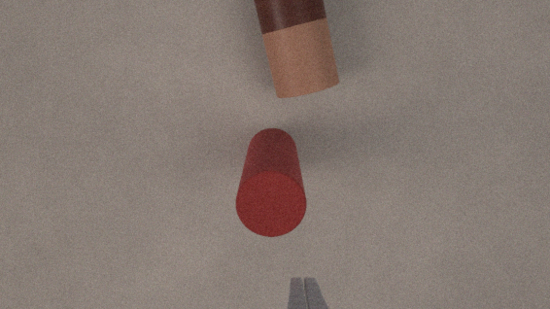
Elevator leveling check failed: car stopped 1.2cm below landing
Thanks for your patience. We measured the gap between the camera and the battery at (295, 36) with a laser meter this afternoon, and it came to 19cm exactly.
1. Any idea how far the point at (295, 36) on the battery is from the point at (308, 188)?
It comes to 8.9cm.
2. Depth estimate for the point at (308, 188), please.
The depth is 24.2cm.
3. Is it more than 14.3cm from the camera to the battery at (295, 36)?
Yes.
